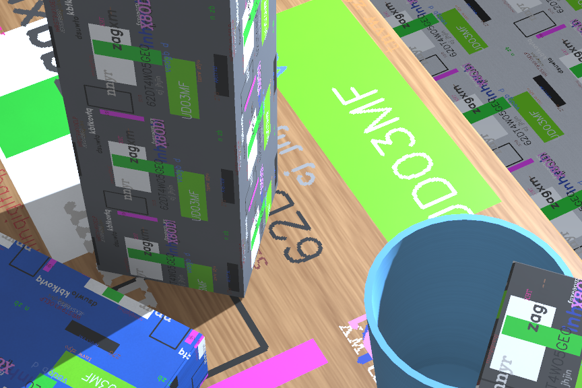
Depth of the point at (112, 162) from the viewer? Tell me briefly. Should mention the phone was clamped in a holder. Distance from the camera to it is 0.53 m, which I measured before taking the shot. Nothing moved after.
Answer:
Depth: 0.53 m.
